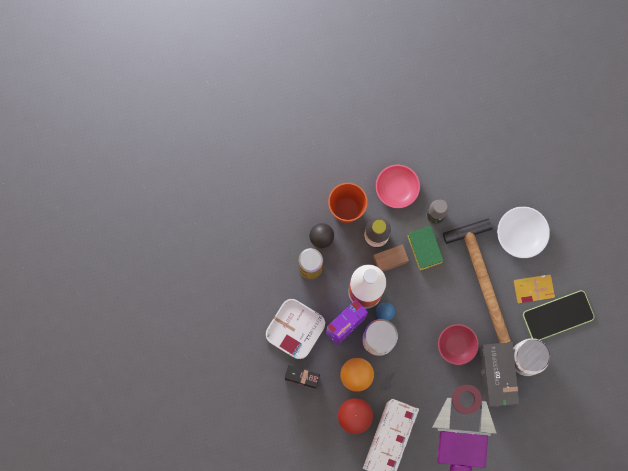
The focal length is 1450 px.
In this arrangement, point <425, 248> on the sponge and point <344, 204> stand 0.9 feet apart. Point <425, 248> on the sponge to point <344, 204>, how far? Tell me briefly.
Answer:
Using the given value, 0.9 feet.
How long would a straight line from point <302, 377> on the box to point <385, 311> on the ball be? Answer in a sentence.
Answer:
It comes to 1 foot.
